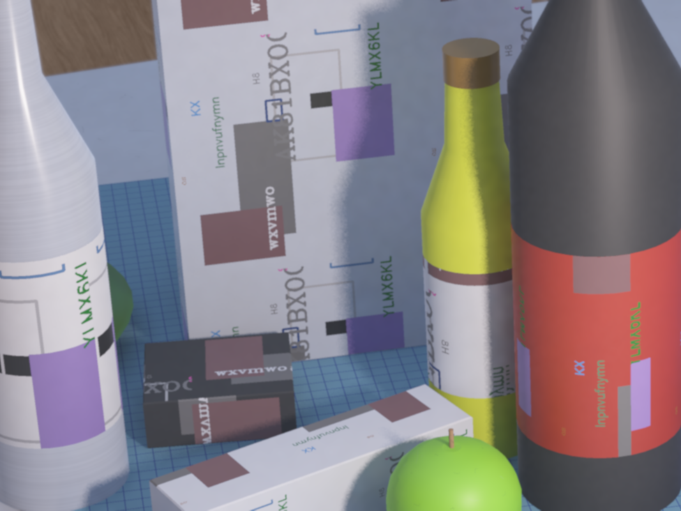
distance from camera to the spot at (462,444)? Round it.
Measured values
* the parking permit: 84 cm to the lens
120 cm
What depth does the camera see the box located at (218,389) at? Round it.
133 cm
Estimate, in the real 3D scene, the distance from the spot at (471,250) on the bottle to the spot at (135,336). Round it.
30 cm
